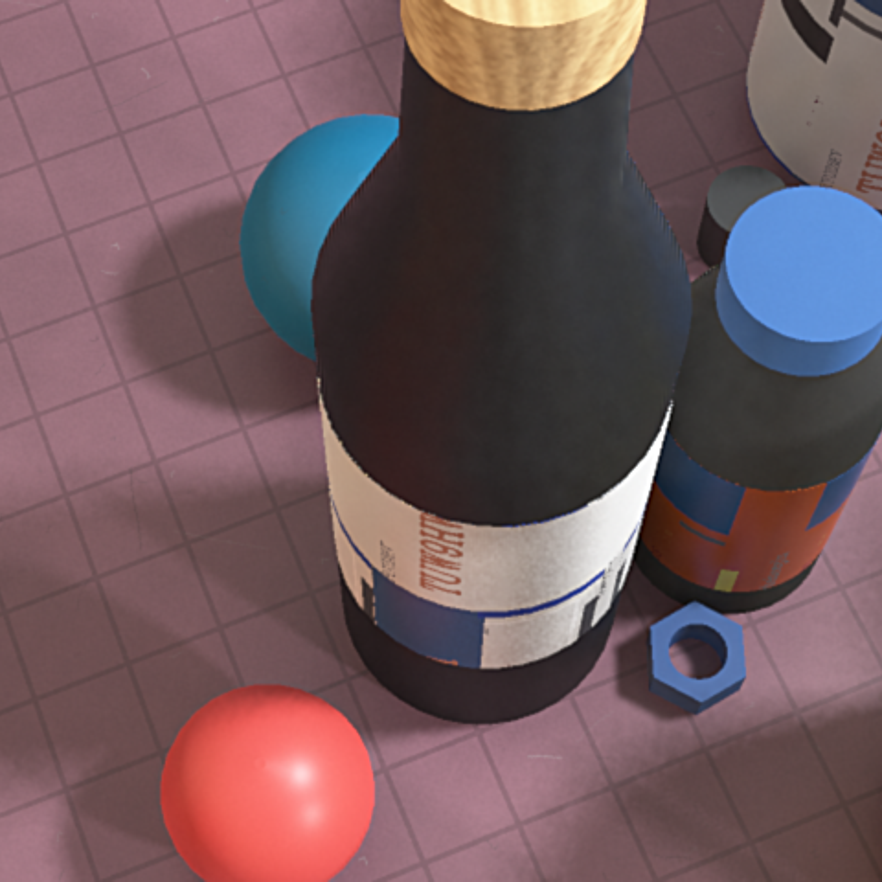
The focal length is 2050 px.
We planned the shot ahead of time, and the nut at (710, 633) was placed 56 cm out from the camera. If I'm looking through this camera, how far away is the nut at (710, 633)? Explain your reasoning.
Distance = 56.0 cm (given)
No estimate is needed, so the answer is 56.0 cm.
